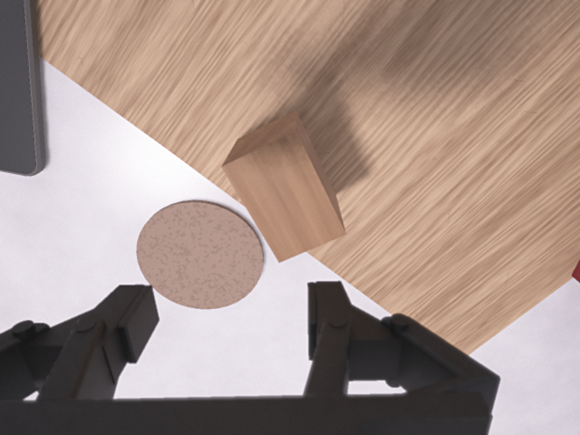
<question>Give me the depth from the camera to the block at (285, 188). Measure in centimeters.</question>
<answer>Estimated at 19.3 centimeters.</answer>
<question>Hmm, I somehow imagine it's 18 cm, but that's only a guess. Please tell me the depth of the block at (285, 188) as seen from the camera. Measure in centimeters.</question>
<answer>I'd say 19.3 centimeters.</answer>
